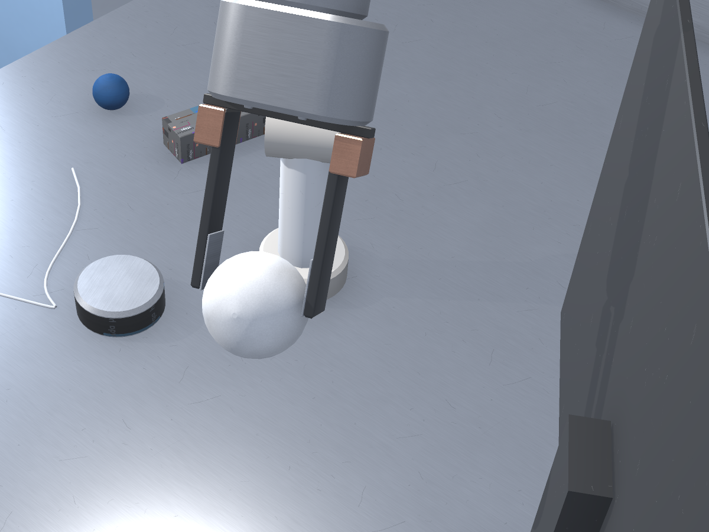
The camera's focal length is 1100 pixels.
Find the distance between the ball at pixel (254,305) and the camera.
approximately 64.7 centimetres

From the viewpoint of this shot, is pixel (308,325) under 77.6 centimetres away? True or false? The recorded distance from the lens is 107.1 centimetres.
false

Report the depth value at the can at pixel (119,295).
approximately 103.4 centimetres

